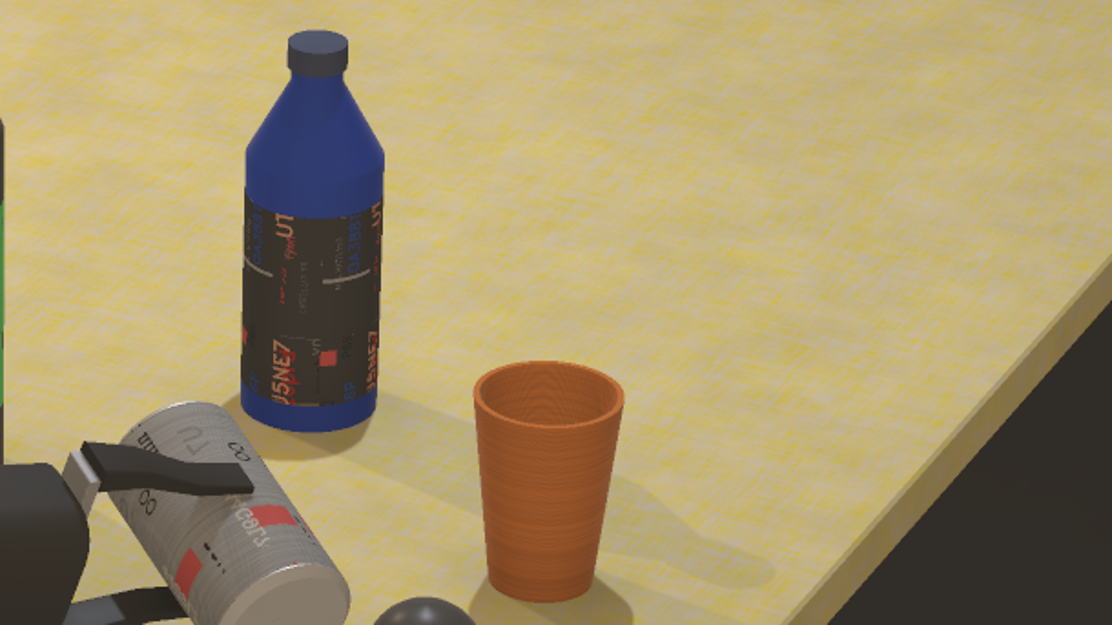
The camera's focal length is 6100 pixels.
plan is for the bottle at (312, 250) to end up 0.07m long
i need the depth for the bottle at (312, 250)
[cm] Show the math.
Real size ≈ 20.8 cm
Edges: (308, 432), (318, 30)
Apparent size = √((318 - 308)² + (432 - 30)²) = 402 px
Distance = focal length × real size / apparent size = 6100 × 20.8 / 402 = 315.6 cm
